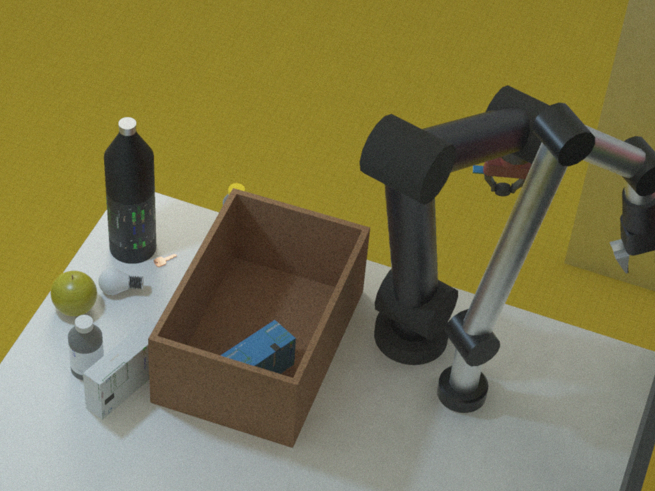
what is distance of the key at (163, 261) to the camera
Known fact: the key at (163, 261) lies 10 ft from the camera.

10 ft

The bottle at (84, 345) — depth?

~9 ft

